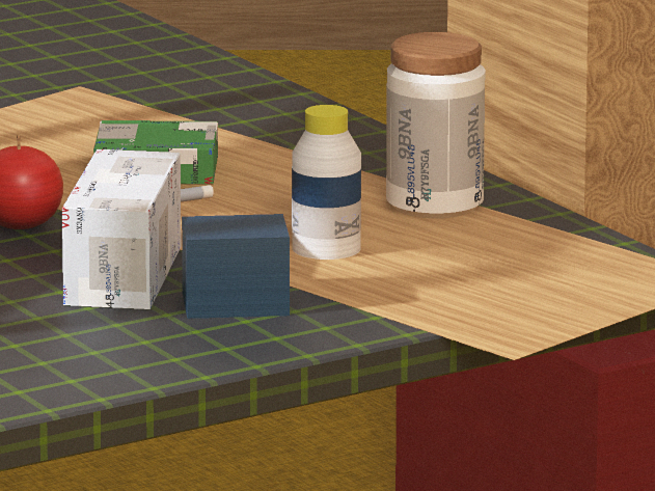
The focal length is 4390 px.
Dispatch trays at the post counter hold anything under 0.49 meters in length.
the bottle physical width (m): 0.05
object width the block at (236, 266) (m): 0.07
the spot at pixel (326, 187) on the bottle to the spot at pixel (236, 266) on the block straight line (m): 0.14
